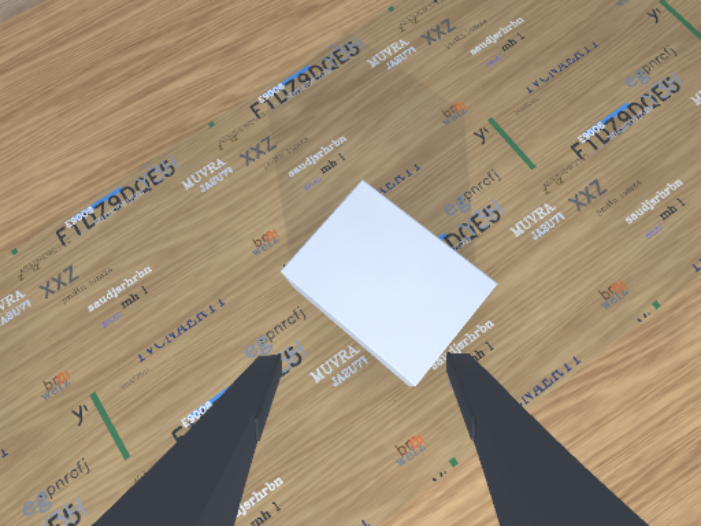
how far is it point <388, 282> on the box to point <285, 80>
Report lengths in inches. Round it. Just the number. 7
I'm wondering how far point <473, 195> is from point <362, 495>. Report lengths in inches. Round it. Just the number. 8
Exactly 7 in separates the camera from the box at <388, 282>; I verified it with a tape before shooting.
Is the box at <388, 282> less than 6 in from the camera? no
